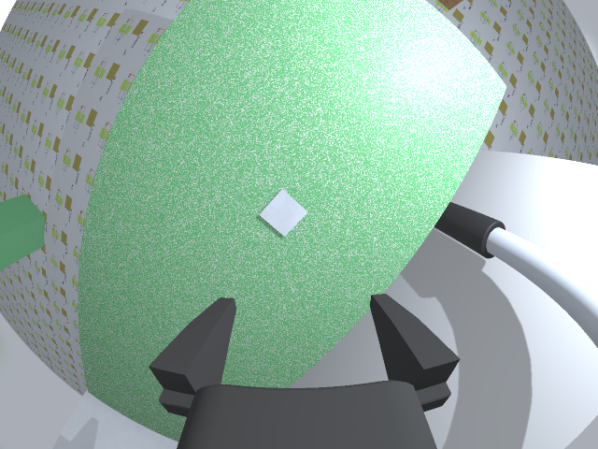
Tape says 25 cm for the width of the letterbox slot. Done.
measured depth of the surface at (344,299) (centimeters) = 42.6
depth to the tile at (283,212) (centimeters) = 36.6
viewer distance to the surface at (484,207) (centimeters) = 55.1
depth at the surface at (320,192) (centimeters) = 36.4
